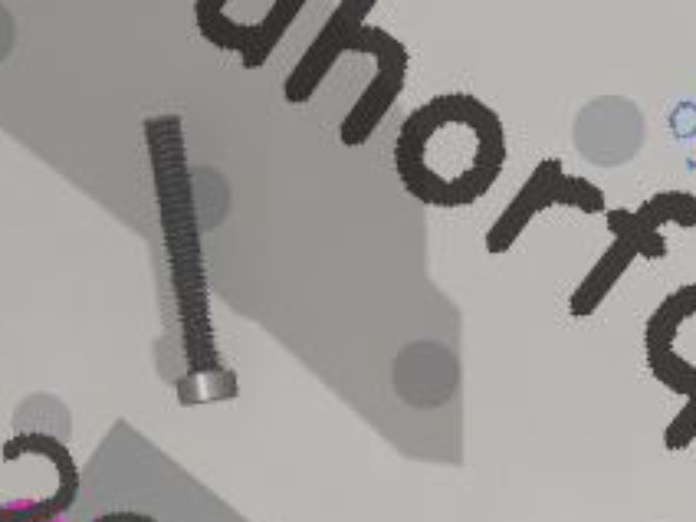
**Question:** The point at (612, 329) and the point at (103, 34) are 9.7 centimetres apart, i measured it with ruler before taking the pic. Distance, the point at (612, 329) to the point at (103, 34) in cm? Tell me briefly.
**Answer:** 9.7 centimeters, as you mentioned.

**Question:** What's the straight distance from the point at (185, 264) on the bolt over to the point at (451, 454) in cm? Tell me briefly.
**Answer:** Straight line: 5.2 centimeters.

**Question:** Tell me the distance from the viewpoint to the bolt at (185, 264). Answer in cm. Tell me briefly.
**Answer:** It's 22.4 centimeters away.

